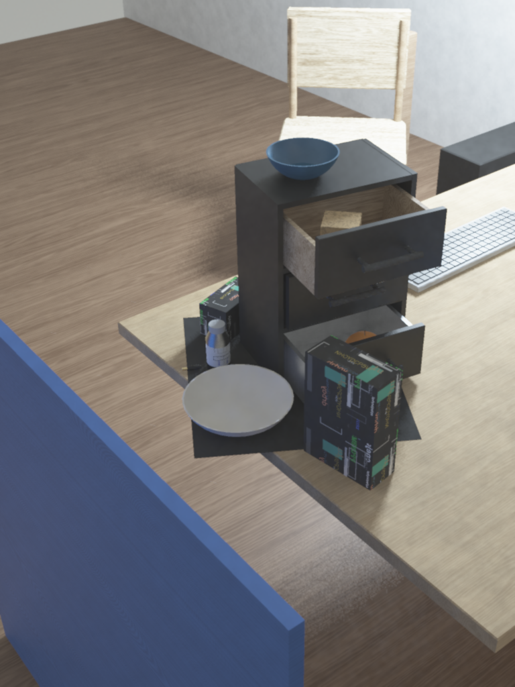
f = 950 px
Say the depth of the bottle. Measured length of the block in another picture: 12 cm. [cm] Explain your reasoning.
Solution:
Actual size ≈ 8.9 cm
Endpoints: (216, 319), (218, 366)
Size in pixels = √((218 - 216)² + (366 - 319)²) = 47 px
Distance = focal length × actual size / size in pixels = 950 × 8.9 / 47 = 179.9 cm
